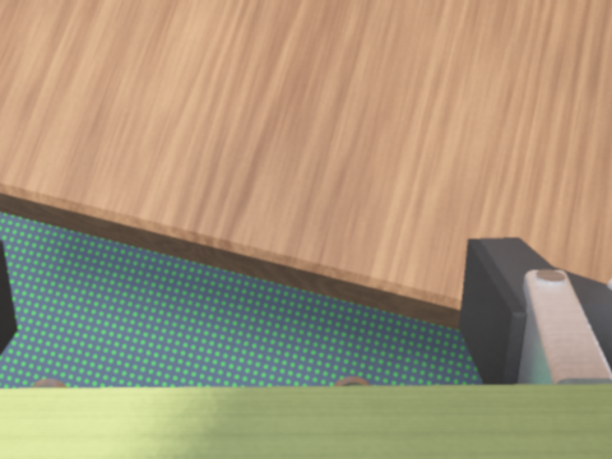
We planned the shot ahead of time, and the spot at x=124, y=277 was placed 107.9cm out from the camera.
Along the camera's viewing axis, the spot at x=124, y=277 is 107.9cm out.
